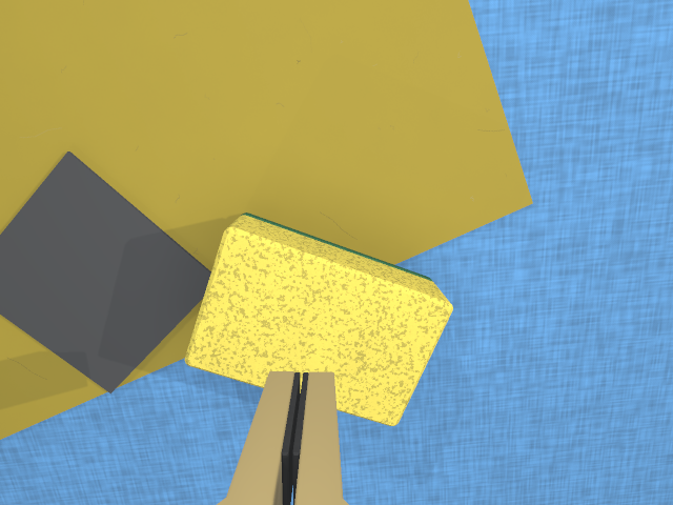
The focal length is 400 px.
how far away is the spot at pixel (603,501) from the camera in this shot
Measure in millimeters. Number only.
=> 268
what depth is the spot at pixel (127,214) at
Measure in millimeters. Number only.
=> 201
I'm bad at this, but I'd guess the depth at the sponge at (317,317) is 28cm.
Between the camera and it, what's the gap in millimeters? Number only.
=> 180
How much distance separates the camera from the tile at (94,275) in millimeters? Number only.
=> 209
